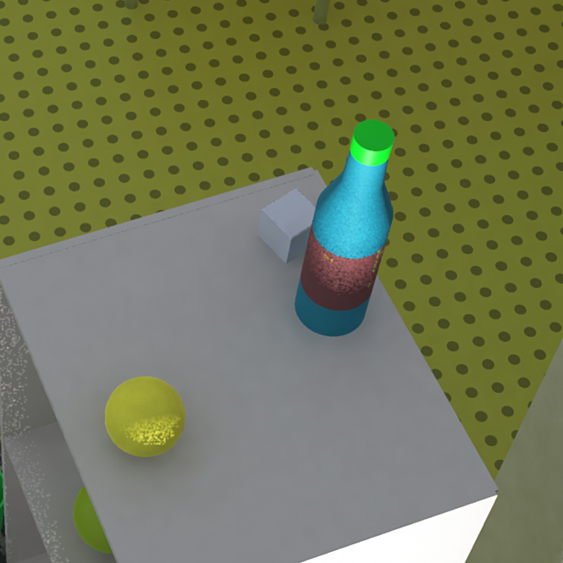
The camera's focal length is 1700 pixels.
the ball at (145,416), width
roughly 0.2 feet
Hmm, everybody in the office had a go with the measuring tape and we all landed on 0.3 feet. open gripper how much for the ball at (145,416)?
The answer is 0.3 feet.
